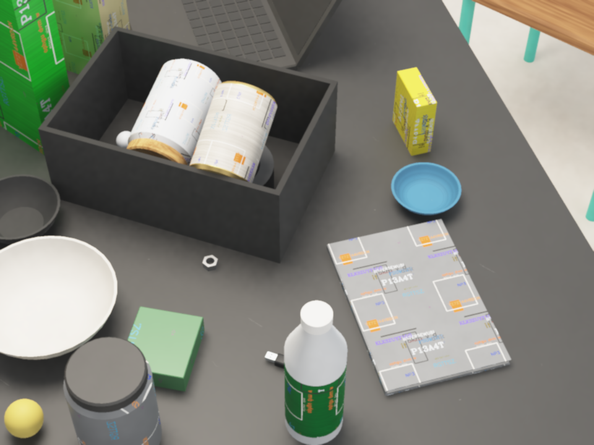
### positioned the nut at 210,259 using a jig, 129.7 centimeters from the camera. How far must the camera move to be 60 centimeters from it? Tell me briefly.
That comes to 69.7 centimeters.

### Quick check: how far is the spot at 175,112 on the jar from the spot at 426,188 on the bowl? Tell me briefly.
I get 32.9 centimeters.

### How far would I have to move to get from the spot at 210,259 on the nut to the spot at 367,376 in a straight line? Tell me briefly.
It comes to 24 centimeters.

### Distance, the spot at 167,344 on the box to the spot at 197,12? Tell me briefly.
I get 59.2 centimeters.

